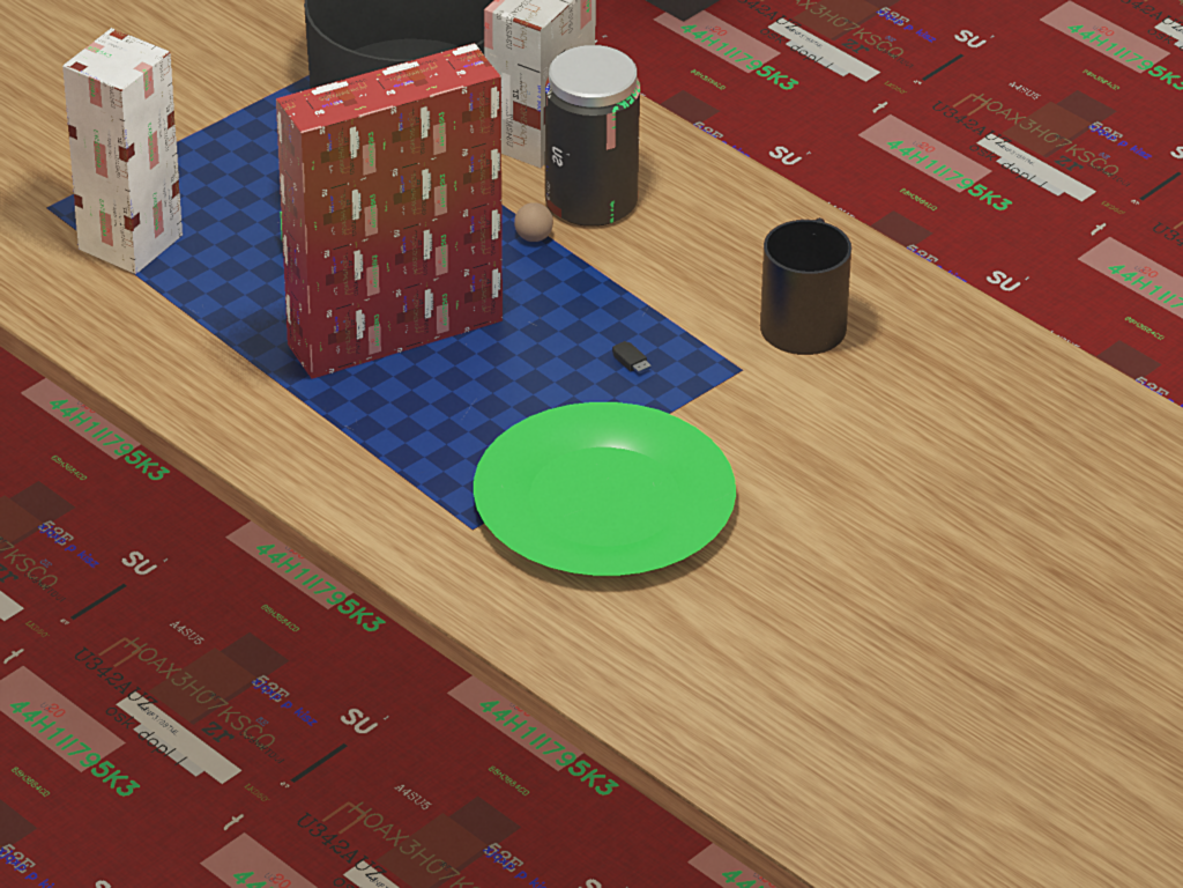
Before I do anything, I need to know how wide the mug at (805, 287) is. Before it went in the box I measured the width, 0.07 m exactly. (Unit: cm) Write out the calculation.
Real size ≈ 7.0 cm, as given
No estimate is needed, so the answer is 7.0 cm.
